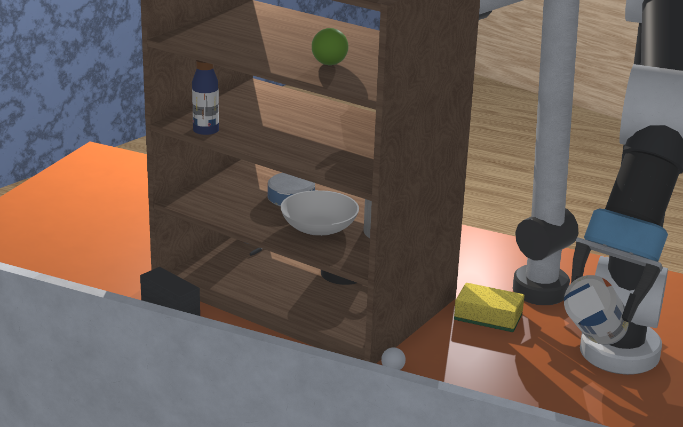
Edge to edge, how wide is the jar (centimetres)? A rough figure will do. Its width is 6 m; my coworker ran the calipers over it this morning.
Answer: About 6 cm, going by the photo. Is 6 m a typo?
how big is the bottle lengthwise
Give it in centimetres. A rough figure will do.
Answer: 12 cm
